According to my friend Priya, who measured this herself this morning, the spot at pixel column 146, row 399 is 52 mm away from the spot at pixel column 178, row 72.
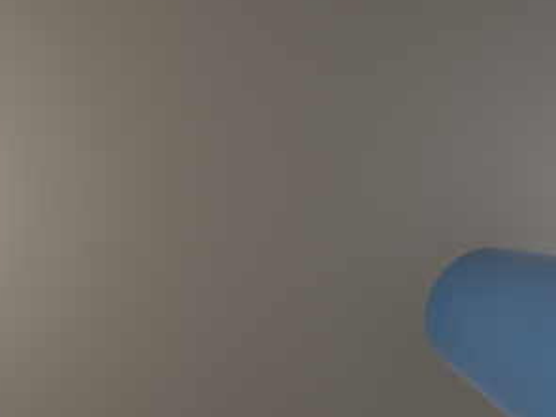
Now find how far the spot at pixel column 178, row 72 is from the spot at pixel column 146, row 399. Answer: 52 mm
